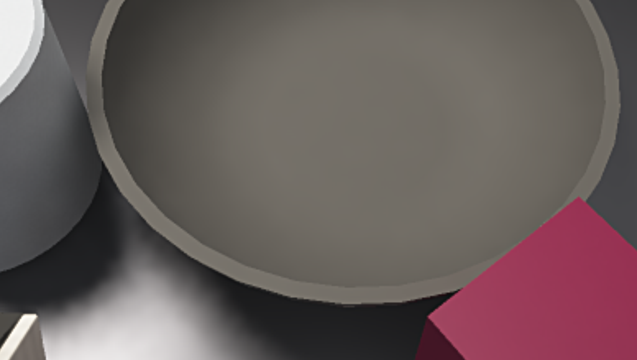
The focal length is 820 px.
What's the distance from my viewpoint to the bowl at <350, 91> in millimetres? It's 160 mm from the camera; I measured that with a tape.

160 mm

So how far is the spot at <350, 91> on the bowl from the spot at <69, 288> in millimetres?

62 mm

